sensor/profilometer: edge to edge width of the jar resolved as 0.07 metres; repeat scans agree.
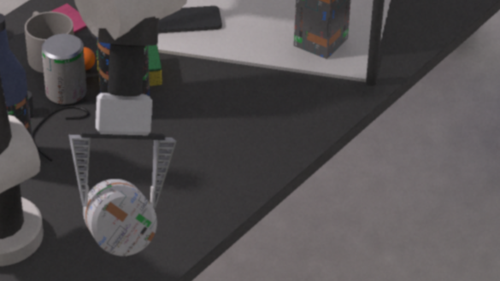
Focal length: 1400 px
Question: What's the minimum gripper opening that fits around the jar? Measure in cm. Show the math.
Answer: Actual size ≈ 7.0 cm (from the question)
There's nothing to calculate: the width is 7.0 cm.
